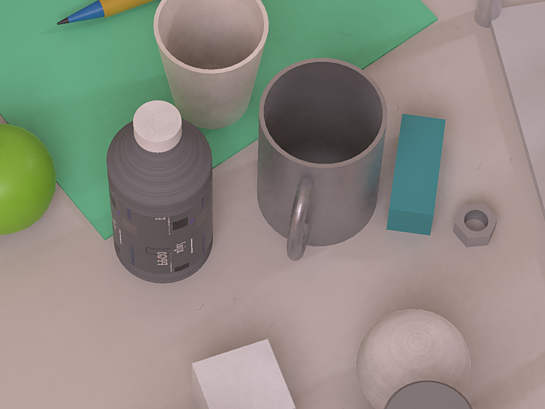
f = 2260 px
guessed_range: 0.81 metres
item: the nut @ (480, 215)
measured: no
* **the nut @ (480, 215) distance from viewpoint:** 1.55 metres
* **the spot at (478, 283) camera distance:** 1.53 metres
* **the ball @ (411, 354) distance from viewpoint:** 1.42 metres
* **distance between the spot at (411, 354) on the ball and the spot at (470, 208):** 0.16 metres
